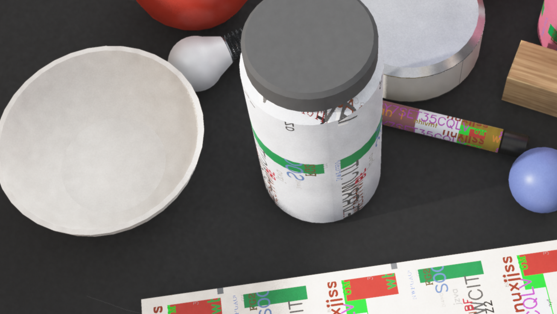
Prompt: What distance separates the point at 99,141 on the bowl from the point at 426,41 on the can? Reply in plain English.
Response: 19.6 centimeters

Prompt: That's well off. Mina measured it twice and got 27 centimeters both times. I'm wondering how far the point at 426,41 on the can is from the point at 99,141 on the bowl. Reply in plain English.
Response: 27 centimeters, going by the figure you gave.

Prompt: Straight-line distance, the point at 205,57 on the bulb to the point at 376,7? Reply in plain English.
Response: It comes to 14 centimeters.

